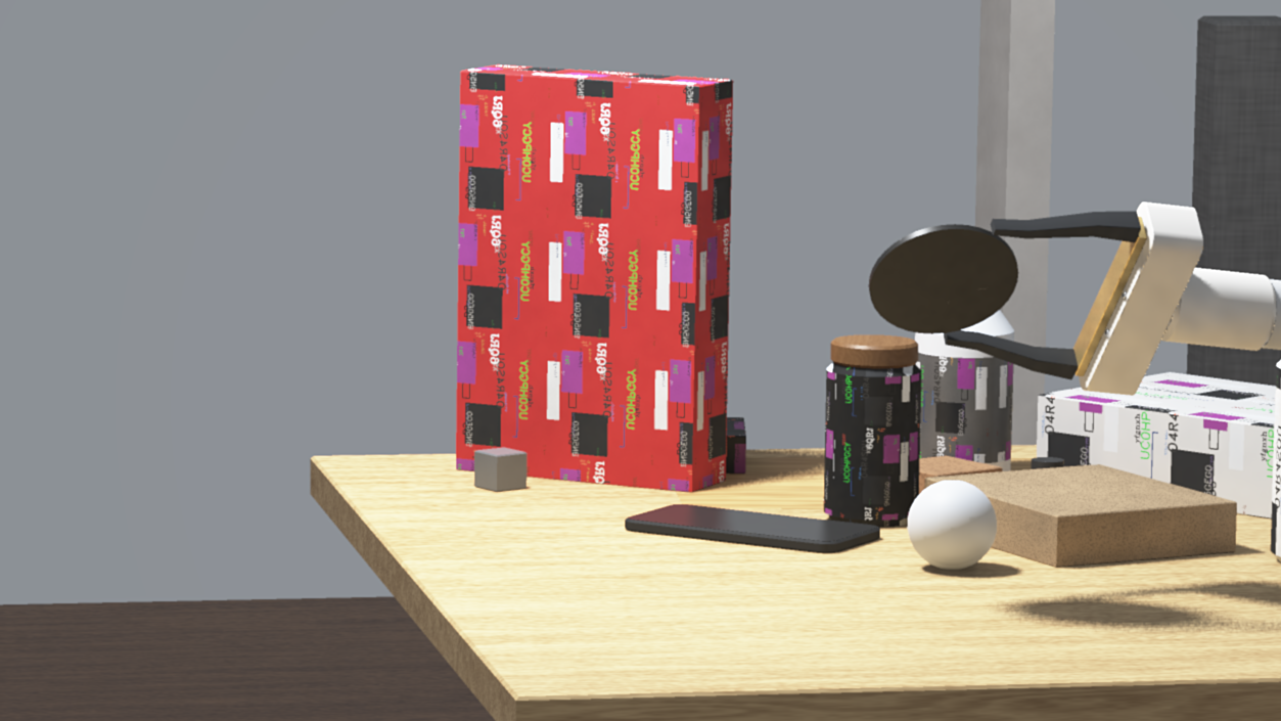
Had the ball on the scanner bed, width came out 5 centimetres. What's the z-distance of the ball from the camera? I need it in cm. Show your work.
Real size = 5.0 cm (as stated)
Edge pixels: (908, 525), (996, 525)
Apparent size = 996 - 908 = 88 px
Focal length ~ 5620 px
Depth = focal length * real size / apparent size = 5620 * 5.0 / 88 = 319.3 cm
